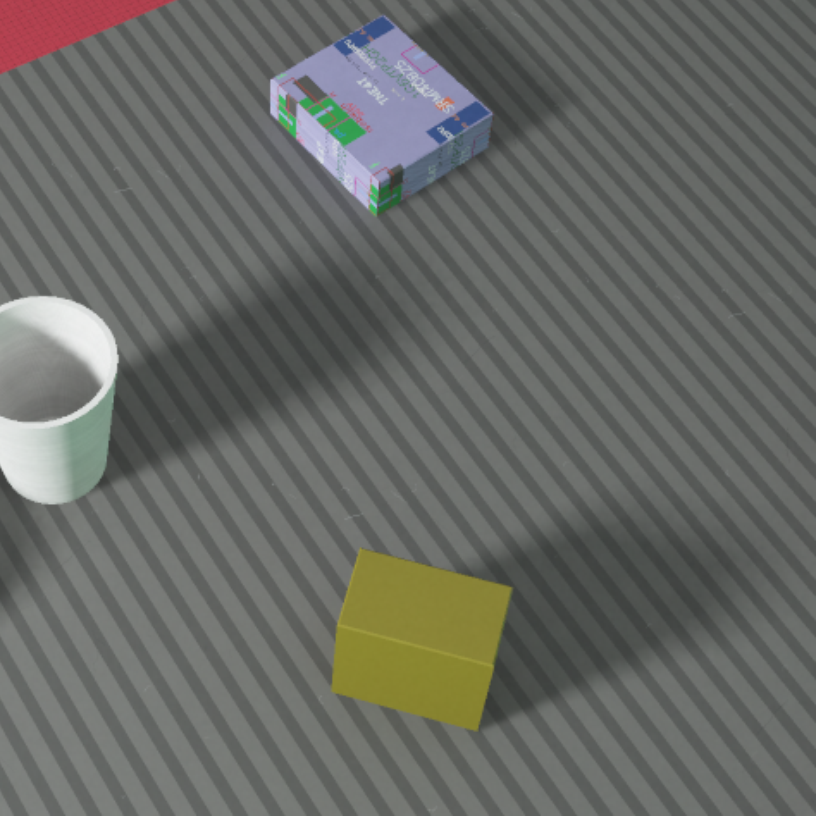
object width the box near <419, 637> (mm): 63
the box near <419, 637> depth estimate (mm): 739
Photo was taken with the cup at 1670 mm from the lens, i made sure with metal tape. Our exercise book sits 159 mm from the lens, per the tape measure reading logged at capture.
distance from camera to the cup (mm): 1670
